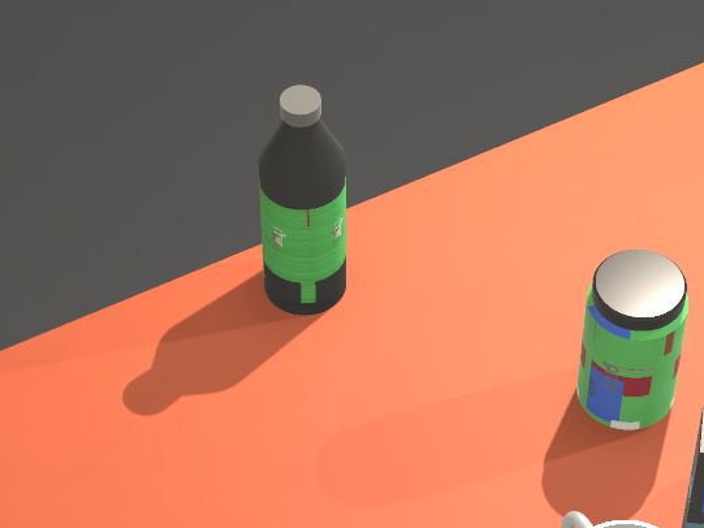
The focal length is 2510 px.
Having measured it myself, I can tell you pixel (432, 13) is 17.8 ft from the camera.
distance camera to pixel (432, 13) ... 17.8 ft.
